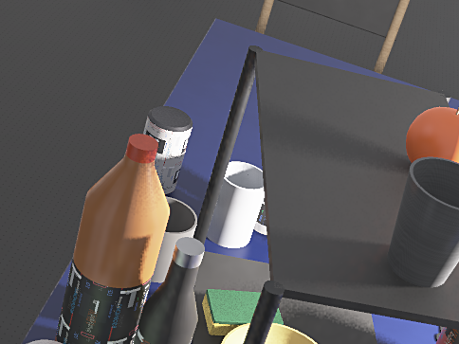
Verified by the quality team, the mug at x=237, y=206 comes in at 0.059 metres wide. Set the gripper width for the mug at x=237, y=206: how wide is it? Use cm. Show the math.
Actual span = 5.9 cm (from the question)
So the width is 5.9 cm.
